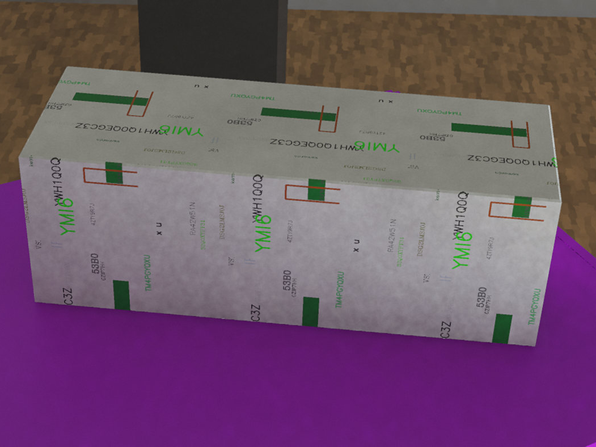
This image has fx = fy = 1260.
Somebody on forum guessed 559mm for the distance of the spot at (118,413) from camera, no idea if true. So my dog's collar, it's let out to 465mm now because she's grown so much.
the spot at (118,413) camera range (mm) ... 479
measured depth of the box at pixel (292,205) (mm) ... 489
